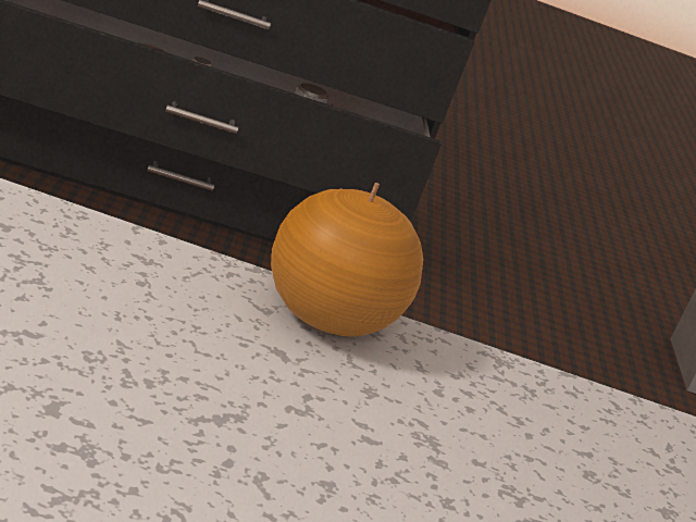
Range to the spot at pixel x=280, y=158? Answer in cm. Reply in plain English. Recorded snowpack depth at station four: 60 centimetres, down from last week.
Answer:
The z-distance from the camera to the spot at pixel x=280, y=158 is 217.4 centimetres.
